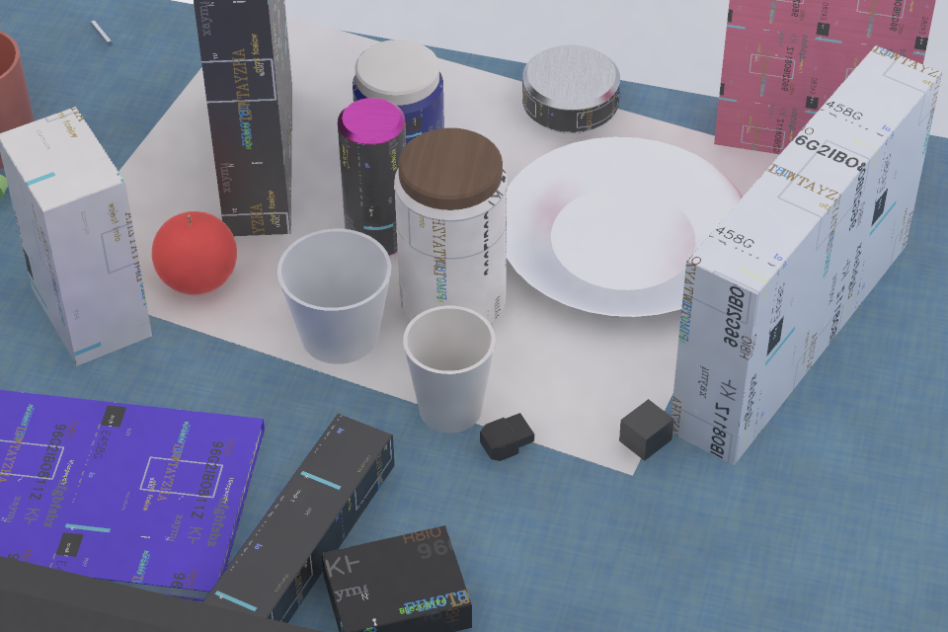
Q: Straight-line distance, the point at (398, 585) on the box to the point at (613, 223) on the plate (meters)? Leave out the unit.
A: 0.42
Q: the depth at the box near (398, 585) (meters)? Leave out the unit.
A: 1.46
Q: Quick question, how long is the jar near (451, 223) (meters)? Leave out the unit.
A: 0.14
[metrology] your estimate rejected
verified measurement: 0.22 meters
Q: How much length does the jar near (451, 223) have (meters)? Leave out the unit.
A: 0.22
